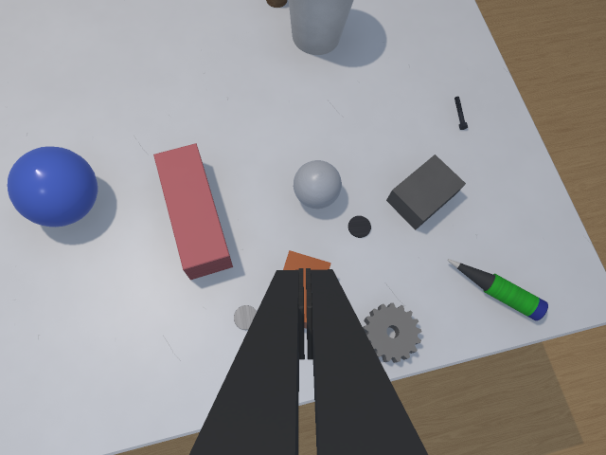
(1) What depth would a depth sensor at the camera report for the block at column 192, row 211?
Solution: ~37.5 centimetres
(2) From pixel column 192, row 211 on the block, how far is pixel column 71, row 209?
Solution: ~9.5 centimetres
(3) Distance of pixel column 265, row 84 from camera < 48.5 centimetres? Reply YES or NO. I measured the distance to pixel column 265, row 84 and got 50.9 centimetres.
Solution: NO
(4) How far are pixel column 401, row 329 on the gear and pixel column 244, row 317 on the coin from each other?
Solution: ~14.1 centimetres
